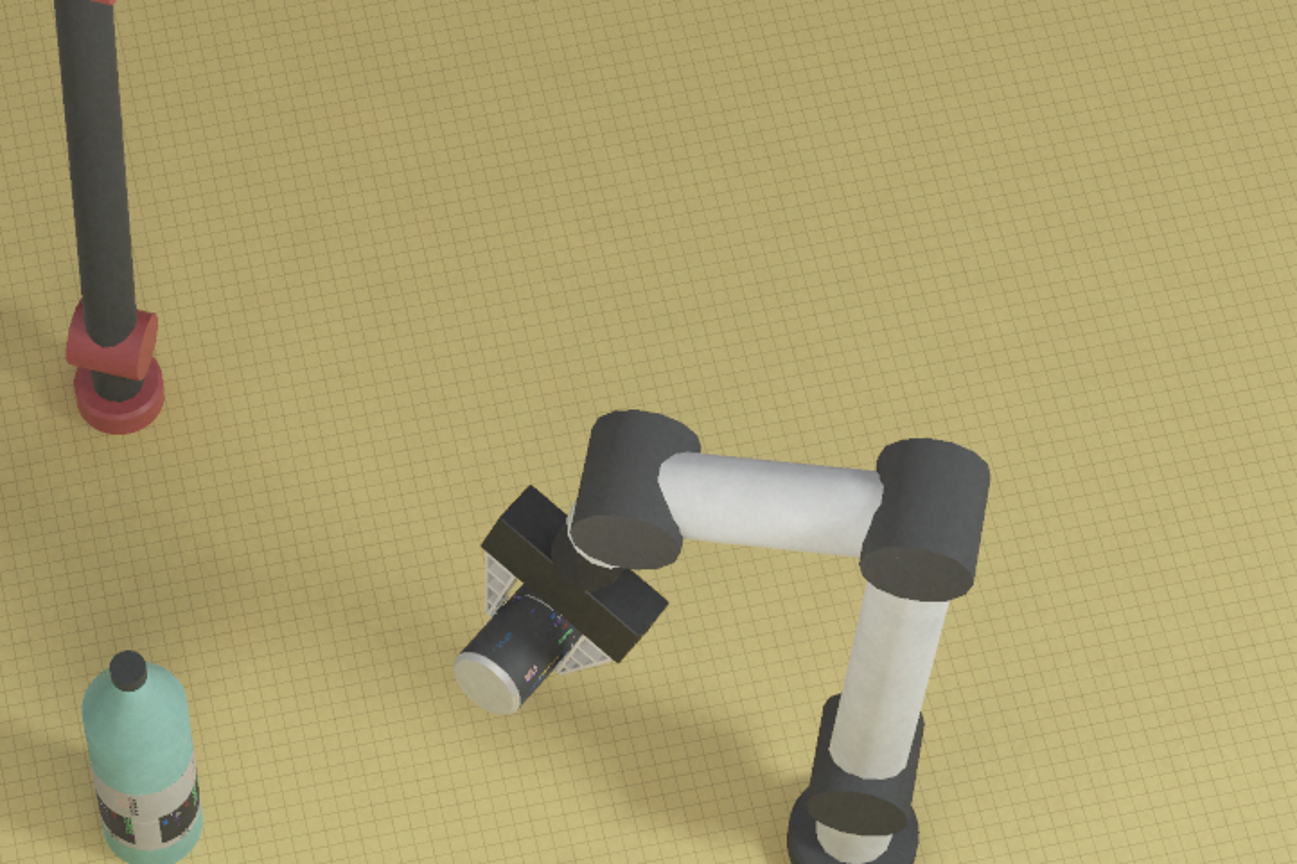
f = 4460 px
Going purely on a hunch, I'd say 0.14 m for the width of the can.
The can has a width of 0.06 m.
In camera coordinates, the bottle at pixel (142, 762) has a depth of 3.69 m.
